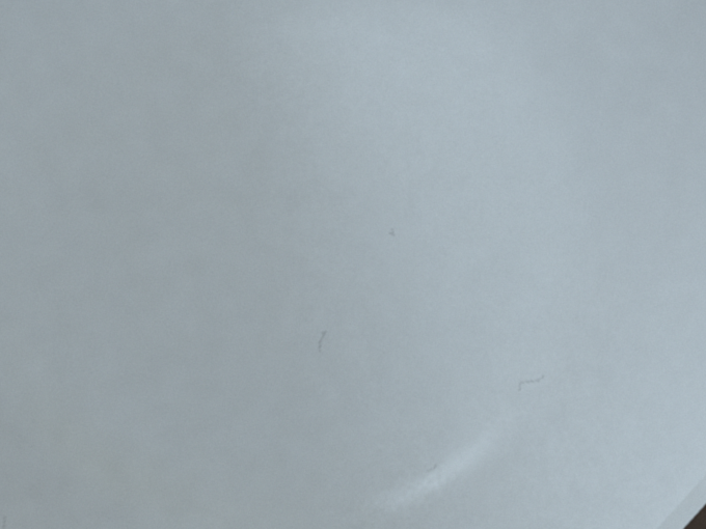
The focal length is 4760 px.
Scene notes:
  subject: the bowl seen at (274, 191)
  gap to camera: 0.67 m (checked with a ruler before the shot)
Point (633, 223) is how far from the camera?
0.662 m
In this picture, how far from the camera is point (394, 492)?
0.657 m
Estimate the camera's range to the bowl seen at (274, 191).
0.67 m
